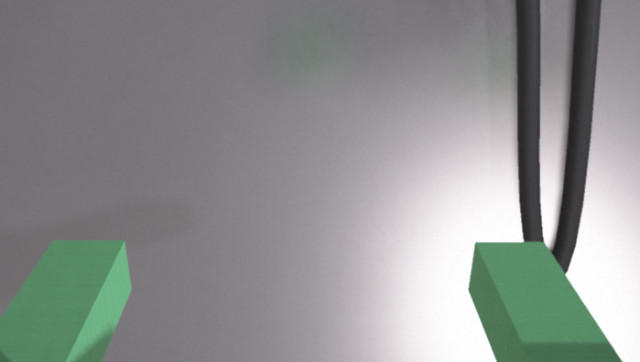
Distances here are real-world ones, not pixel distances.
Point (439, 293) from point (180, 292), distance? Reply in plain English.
Around 86 mm.
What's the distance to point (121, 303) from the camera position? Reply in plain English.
It's about 112 mm away.
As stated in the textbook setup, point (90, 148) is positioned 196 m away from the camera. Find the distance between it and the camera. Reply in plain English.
That 196 m doesn't fit this picture. I'd estimate 196 mm.
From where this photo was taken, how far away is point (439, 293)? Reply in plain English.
194 mm.
